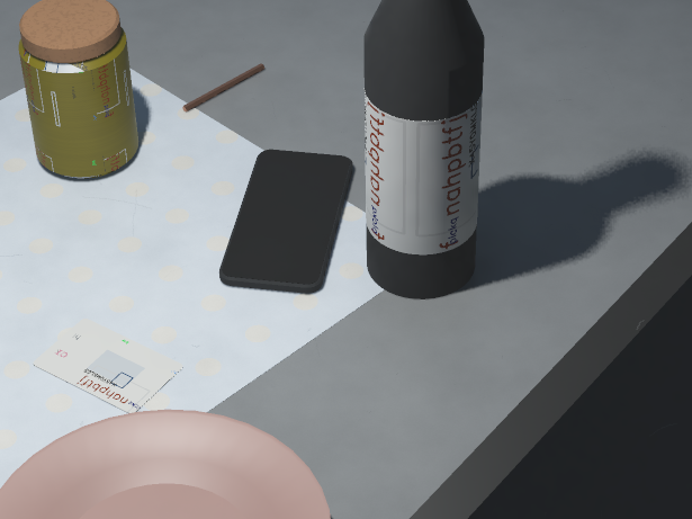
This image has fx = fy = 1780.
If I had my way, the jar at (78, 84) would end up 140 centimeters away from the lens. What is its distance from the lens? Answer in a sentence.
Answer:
The camera is separated from the jar at (78, 84) by 126.5 centimeters.
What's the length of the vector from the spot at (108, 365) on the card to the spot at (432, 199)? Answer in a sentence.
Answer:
Between the spot at (108, 365) on the card and the spot at (432, 199), the distance is 23.9 centimeters.
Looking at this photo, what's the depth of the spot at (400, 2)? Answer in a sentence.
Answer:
Measured from the camera, the spot at (400, 2) is 109 centimeters away.
